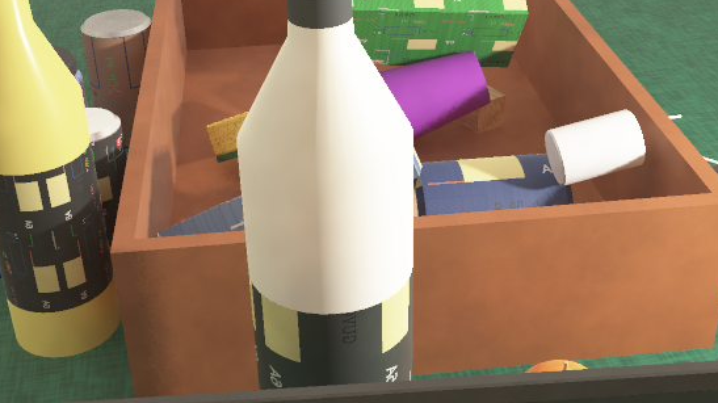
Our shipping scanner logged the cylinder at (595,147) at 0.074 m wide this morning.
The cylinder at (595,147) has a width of 0.074 m.
